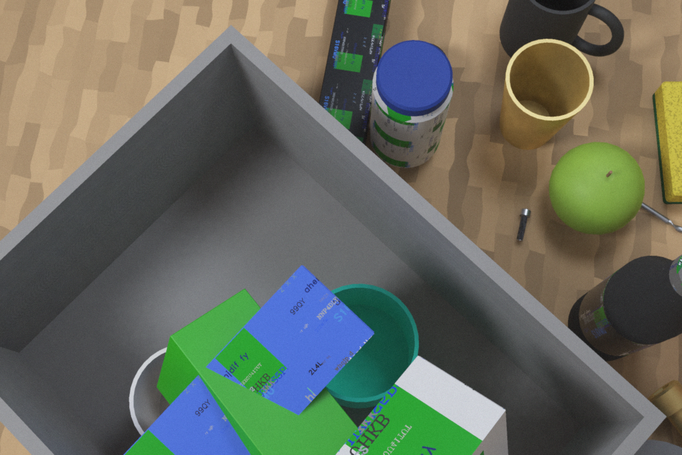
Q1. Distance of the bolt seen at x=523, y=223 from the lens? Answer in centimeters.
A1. 80.2 cm

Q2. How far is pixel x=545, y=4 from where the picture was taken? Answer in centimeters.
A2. 85.5 cm

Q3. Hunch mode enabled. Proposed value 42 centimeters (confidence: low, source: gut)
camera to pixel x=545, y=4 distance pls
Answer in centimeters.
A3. 85.5 cm

